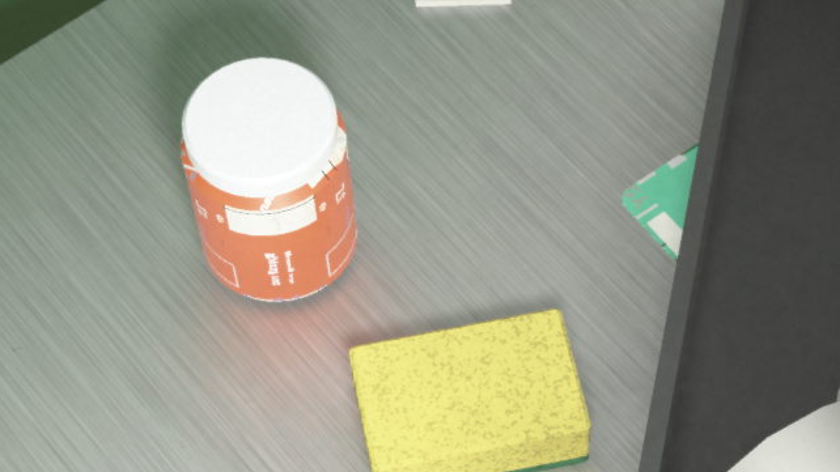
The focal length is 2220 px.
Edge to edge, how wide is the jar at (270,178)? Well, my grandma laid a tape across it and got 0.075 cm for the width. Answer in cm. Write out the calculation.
0.075 cm can't be right, so I'll go by the picture.
Depth ≈ 103.9 cm
Opposite edges: (189, 189), (349, 169)
Size in the image = √((349 − 189)² + (189 − 169)²) = 161 px
Actual size = depth × size in the image / focal length = 103.9 × 161 / 2220 = 7.5 cm
